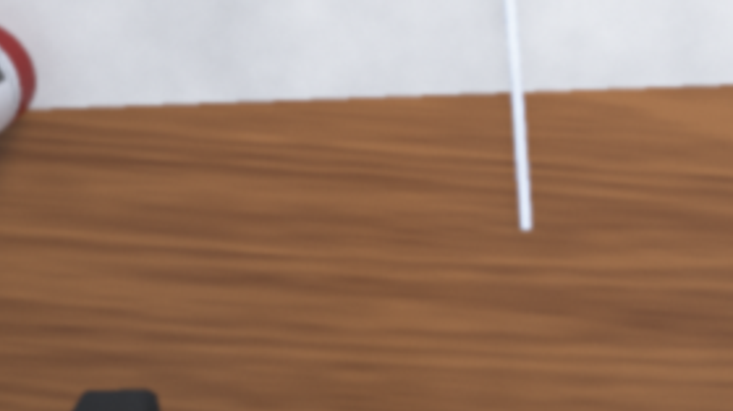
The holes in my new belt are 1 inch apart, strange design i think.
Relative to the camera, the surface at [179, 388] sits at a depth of 17 inches.
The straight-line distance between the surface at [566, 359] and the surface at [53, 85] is 10 inches.
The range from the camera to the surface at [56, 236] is 16 inches.
